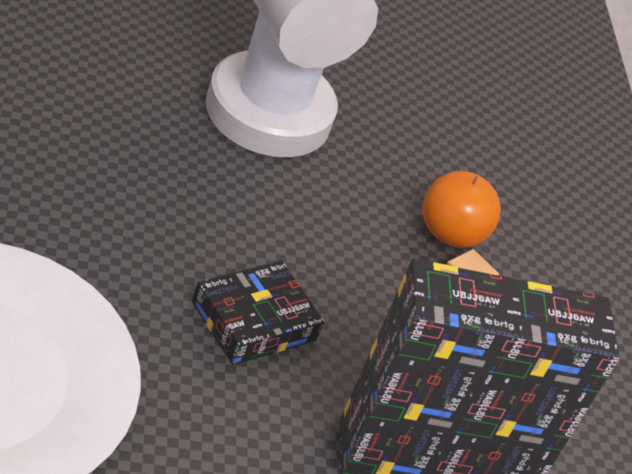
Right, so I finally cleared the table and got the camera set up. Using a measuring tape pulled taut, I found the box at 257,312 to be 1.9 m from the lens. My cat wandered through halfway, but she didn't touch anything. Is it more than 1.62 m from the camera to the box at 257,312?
Yes.
